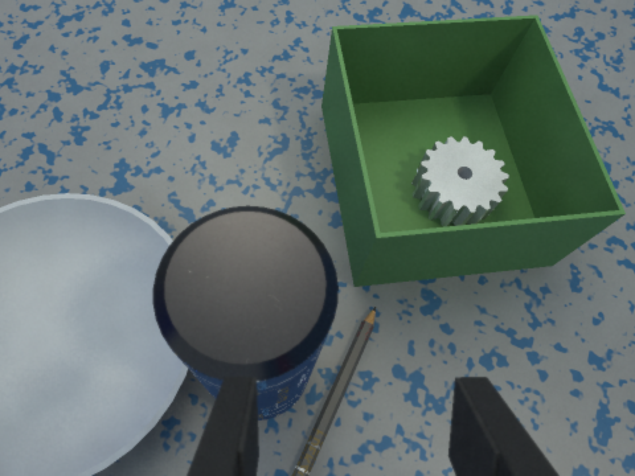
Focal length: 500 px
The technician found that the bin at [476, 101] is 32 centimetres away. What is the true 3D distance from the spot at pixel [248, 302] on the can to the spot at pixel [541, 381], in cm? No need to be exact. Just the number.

19

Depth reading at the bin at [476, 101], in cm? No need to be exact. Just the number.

32

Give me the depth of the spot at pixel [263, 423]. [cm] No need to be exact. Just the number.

23

